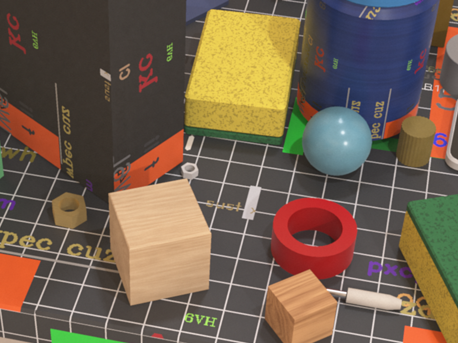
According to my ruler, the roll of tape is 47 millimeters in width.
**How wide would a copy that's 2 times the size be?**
94 millimeters

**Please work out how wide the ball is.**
41 millimeters

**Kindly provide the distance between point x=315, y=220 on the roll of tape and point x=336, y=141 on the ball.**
51 millimeters

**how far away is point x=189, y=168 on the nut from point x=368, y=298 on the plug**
150 millimeters

